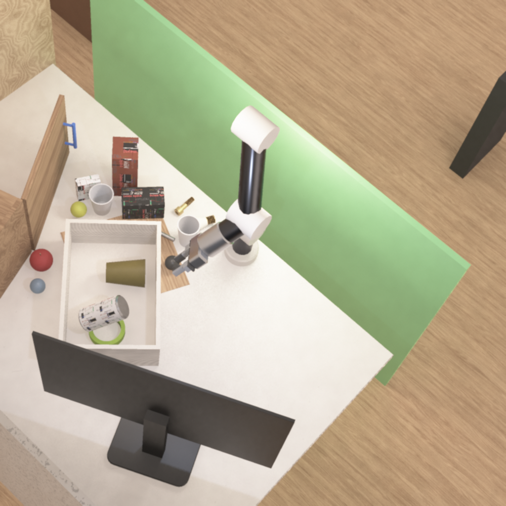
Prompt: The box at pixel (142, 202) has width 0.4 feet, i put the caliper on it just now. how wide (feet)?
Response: 0.4

